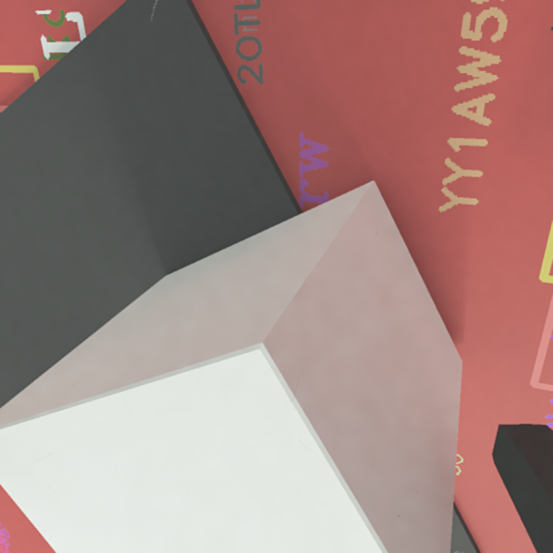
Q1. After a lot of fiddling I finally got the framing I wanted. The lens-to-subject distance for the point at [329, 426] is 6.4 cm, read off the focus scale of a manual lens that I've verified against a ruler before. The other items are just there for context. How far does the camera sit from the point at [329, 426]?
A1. 6.4 cm

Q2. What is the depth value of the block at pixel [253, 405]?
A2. 6.2 cm

